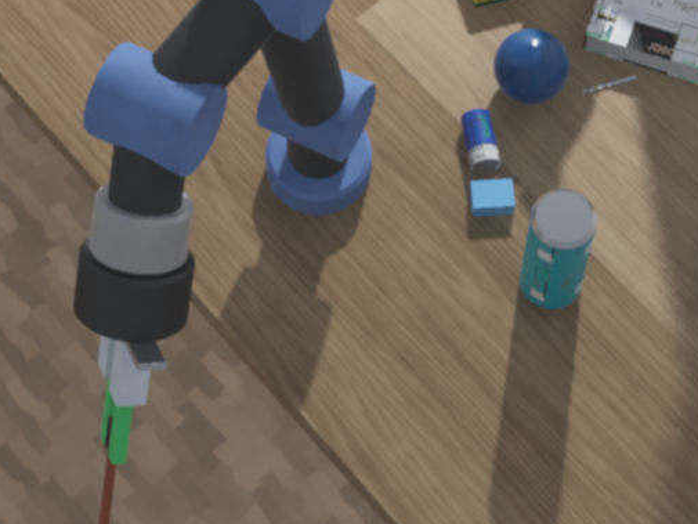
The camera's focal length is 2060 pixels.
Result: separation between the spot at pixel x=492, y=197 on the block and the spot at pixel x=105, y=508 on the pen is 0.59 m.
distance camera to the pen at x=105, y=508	2.12 m
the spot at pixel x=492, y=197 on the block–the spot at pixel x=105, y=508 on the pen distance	0.59 m
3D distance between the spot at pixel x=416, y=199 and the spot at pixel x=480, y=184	0.08 m
